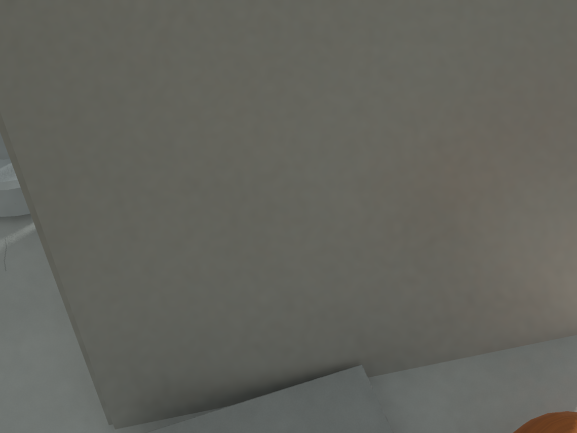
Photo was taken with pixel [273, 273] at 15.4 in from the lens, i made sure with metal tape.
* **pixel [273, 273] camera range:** 15.4 in
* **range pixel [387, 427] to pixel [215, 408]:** 4.2 in
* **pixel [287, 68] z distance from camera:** 11.7 in
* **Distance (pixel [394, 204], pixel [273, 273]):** 2.8 in
